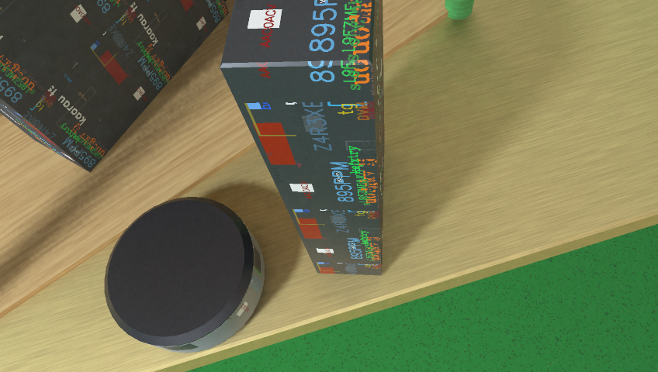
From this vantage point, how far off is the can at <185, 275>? about 25.3 cm
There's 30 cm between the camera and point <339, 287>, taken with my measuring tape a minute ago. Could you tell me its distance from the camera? 30 cm
